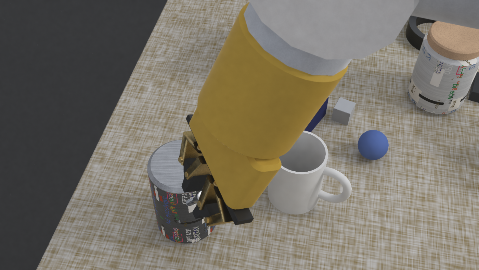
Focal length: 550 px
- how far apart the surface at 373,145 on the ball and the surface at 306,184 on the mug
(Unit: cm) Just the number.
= 12.9
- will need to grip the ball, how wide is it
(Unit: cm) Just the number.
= 3.9
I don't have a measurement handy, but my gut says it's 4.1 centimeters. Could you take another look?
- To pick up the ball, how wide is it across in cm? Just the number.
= 3.9
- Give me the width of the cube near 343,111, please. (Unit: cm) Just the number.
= 2.8
